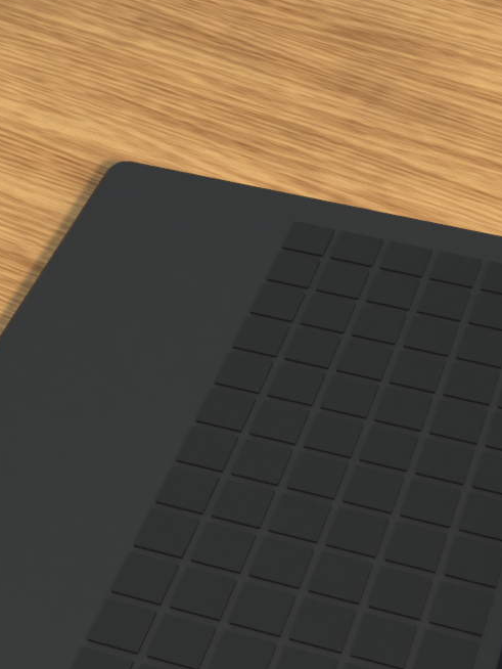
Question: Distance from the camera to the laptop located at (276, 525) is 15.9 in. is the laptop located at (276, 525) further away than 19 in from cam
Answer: nope

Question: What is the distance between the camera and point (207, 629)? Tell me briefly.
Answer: Depth: 15 in.

